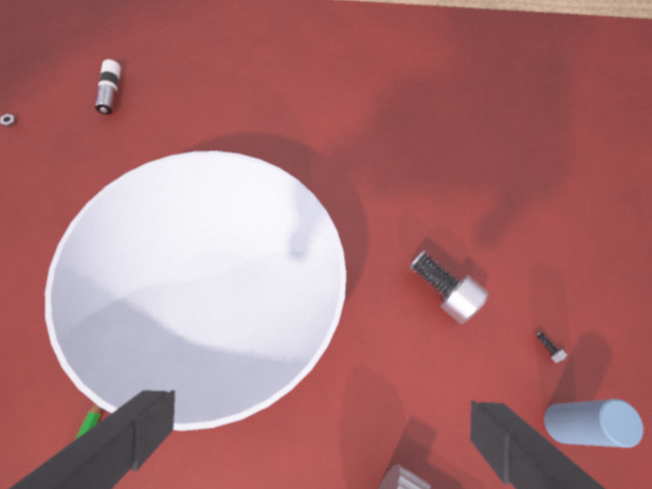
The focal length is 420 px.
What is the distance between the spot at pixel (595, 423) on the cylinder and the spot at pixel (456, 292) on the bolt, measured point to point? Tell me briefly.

That's roughly 108 mm.

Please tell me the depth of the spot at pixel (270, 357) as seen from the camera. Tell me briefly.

The camera is 277 mm from the spot at pixel (270, 357).

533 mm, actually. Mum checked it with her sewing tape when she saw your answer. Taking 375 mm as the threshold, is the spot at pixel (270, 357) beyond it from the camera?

Yes

